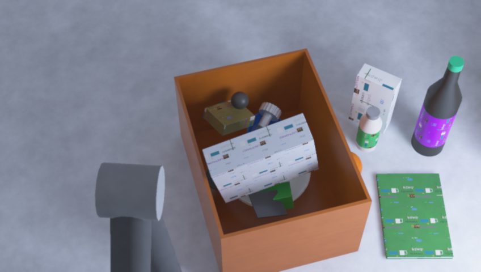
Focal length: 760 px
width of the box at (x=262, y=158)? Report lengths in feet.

Probably around 0.7 feet.

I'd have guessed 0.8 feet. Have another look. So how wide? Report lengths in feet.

Somewhere near 0.7 feet.

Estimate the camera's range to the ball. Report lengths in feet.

The ball sits about 5.4 feet away.

